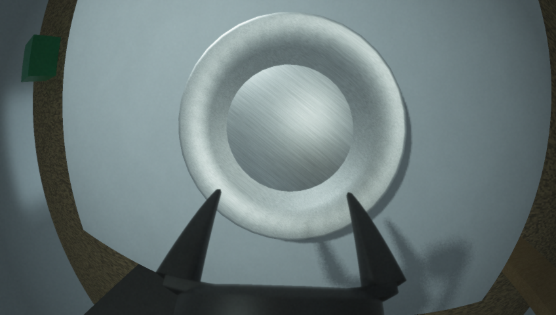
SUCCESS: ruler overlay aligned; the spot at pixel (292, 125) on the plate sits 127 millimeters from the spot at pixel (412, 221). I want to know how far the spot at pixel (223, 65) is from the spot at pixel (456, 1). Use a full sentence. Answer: The spot at pixel (223, 65) and the spot at pixel (456, 1) are 203 millimeters apart.
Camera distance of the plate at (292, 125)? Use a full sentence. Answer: Relative to the camera, the plate at (292, 125) sits at a depth of 143 millimeters.
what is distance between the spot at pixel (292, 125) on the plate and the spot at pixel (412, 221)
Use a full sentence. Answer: The Euclidean distance from the spot at pixel (292, 125) on the plate to the spot at pixel (412, 221) measures 127 millimeters.
